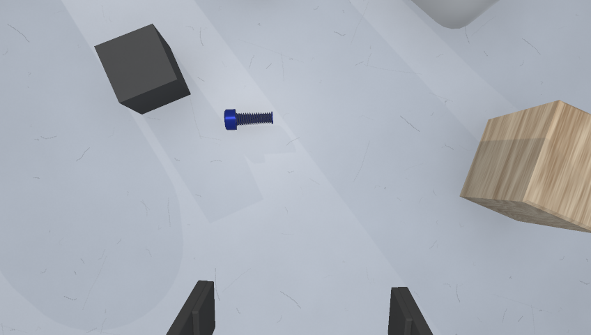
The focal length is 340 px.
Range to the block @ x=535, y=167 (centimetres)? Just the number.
16.7
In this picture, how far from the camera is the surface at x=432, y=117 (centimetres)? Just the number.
22.2
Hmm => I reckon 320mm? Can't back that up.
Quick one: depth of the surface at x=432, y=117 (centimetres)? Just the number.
22.2
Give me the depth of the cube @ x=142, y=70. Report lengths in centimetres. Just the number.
17.8
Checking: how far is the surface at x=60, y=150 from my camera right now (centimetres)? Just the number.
20.4
